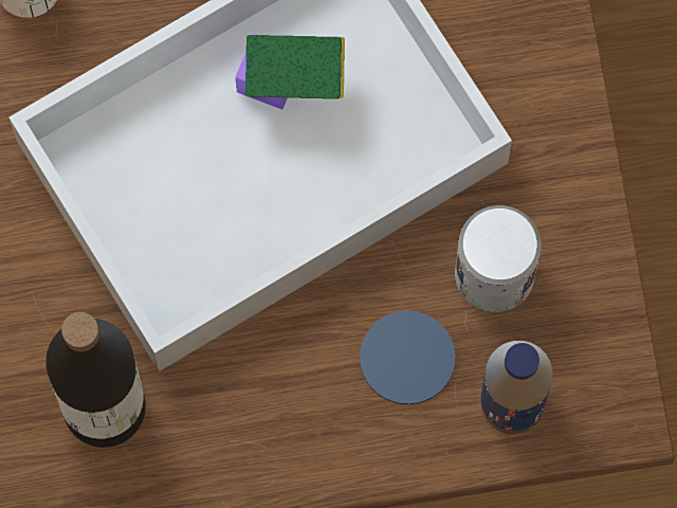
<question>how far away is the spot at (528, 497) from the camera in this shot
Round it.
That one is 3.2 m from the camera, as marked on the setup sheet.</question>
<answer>3.2 m</answer>
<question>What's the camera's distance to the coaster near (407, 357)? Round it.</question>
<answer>2.6 m</answer>
